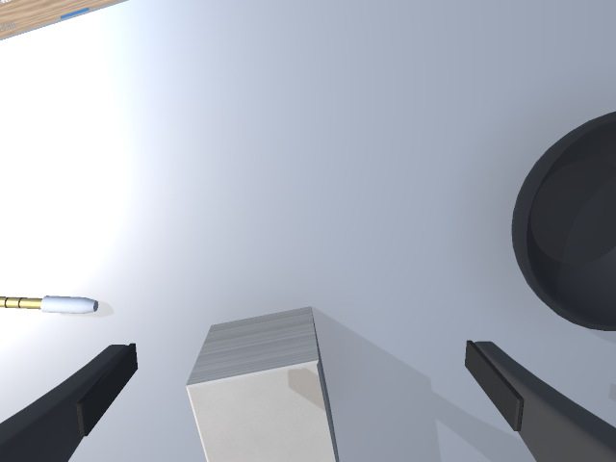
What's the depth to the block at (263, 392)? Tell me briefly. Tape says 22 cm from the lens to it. Depth: 22 cm.
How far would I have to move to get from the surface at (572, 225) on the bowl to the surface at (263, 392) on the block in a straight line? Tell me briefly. I get 24 cm.
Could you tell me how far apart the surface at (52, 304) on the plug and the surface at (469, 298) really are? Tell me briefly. Straight line: 29.3 cm.
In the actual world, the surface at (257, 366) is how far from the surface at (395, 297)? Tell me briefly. 11.9 cm
